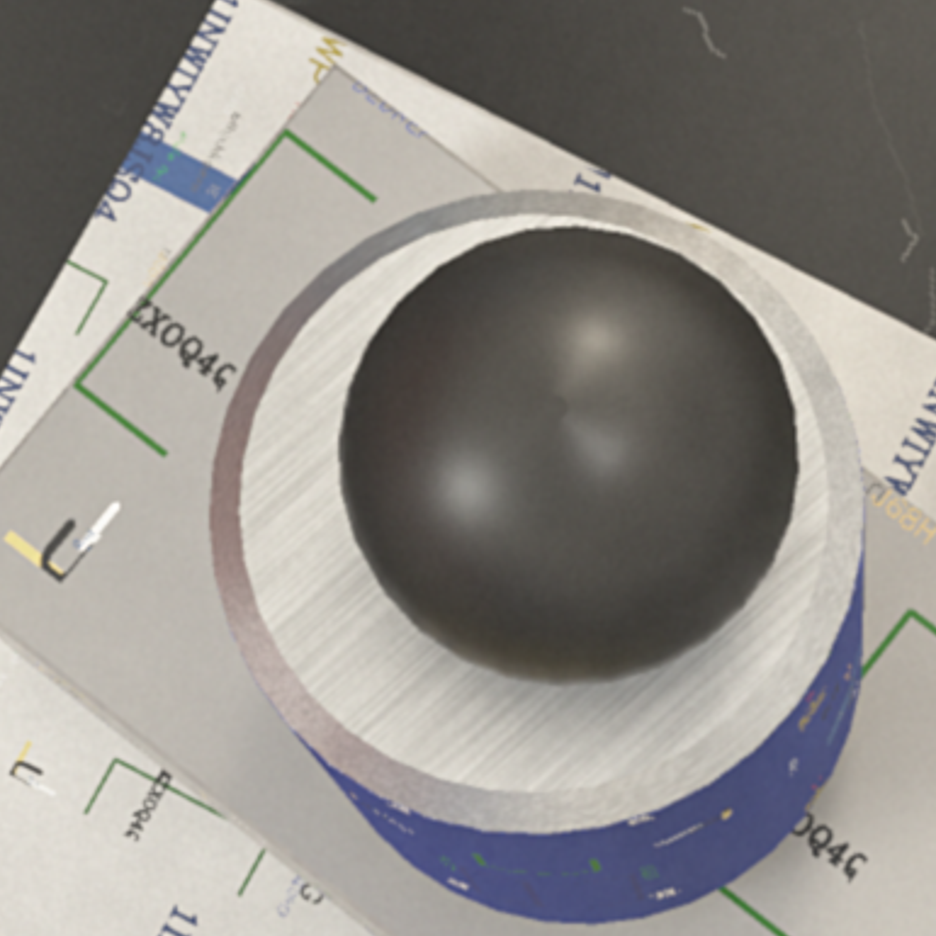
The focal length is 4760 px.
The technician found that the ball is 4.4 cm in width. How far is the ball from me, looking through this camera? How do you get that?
Physical span = 4.4 cm (given)
Opposite edges: (339, 455), (798, 455)
Span in the image = 798 - 339 = 459 px
Distance = focal length × physical span / span in the image = 4760 × 4.4 / 459 = 45.6 cm
